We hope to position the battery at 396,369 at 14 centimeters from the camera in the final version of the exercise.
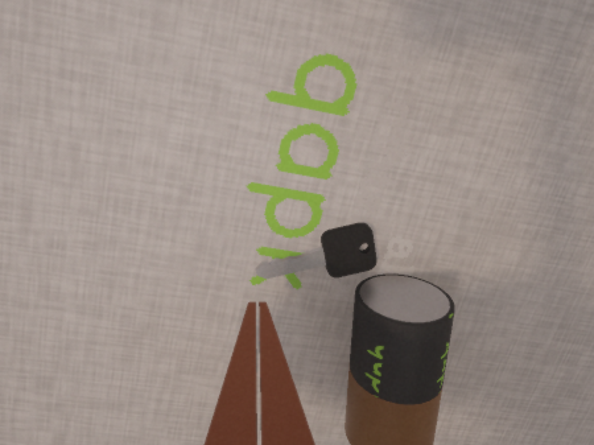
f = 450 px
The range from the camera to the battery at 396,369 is 15.3 centimeters.
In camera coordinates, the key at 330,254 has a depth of 16.6 centimeters.
